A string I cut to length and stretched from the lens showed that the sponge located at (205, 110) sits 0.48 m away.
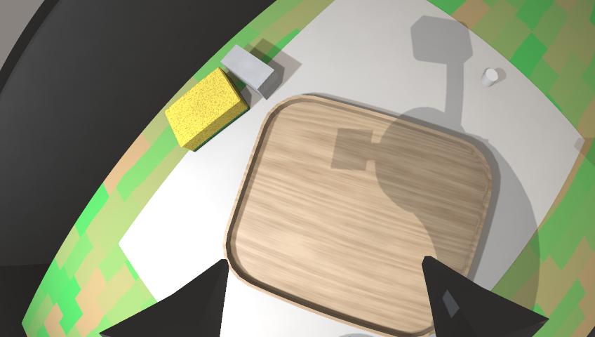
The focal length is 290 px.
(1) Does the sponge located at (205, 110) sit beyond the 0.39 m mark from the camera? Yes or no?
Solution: Yes
